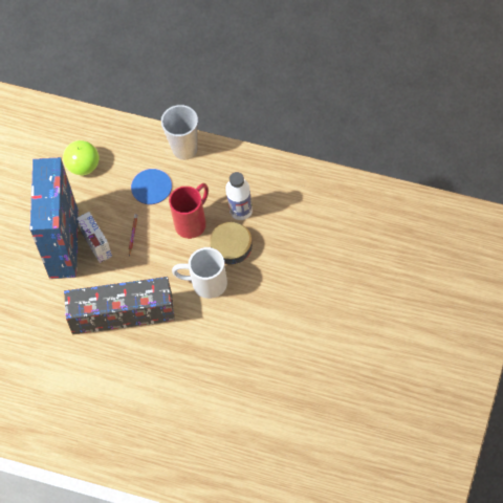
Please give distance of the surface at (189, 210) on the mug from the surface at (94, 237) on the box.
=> The distance is about 0.7ft.
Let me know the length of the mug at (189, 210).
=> Around 0.4ft long.
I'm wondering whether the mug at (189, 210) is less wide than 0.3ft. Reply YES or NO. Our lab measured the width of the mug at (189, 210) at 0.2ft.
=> YES
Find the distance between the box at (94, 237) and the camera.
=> 9.9ft.
